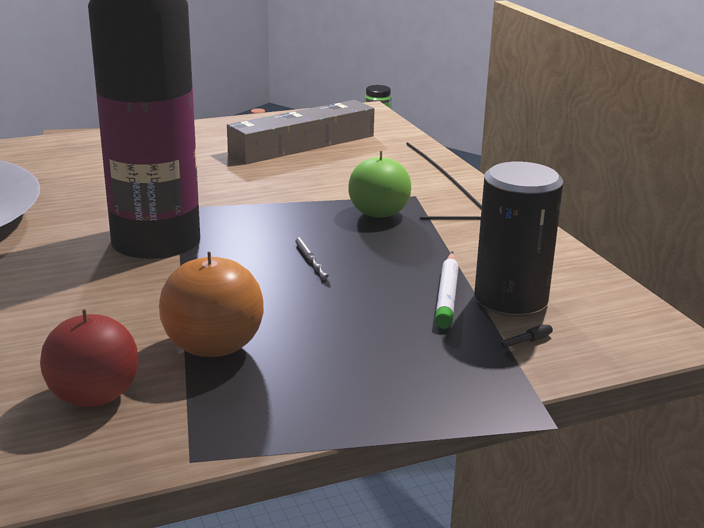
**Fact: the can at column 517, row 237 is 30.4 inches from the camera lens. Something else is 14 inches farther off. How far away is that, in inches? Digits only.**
44.4

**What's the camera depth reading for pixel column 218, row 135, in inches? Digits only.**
47.1

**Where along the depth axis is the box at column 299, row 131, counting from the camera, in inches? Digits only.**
44.8

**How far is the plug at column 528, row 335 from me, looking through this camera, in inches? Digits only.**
30.2

